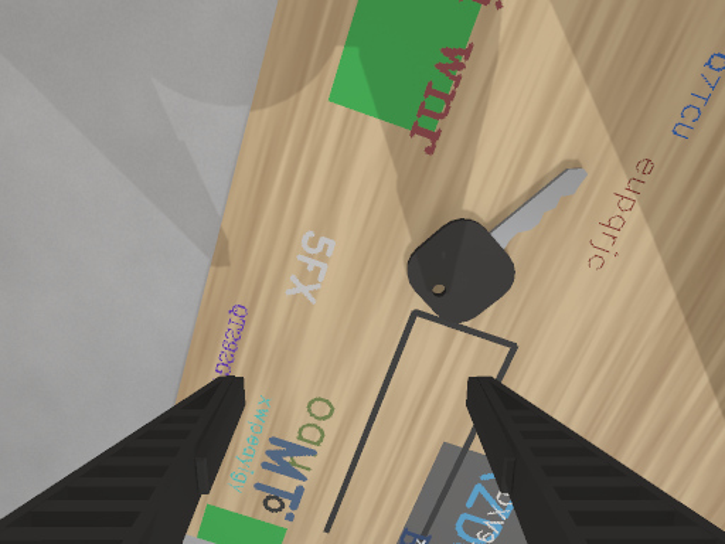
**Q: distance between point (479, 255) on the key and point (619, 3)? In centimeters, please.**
7.3 cm

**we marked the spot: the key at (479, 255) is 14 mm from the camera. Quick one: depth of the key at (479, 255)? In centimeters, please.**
14 mm can't be right. It looks like about 14.2 cm.

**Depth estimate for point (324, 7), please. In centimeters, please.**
12.9 cm

